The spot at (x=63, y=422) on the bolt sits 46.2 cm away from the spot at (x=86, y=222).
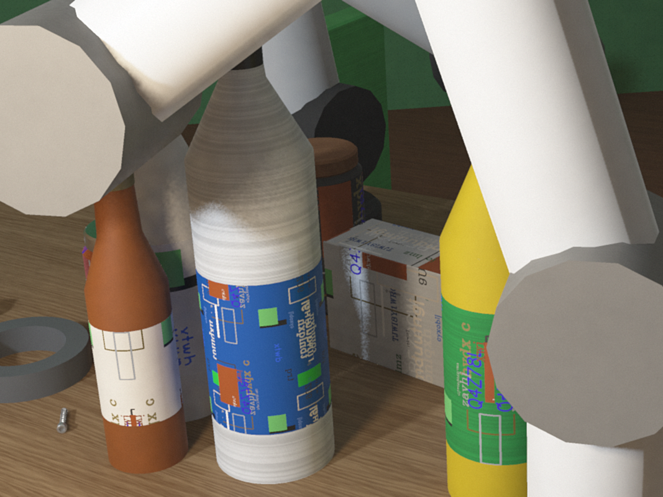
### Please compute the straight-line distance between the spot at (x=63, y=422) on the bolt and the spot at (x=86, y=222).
46.2 cm.

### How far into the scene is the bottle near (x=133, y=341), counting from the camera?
92.6 cm.

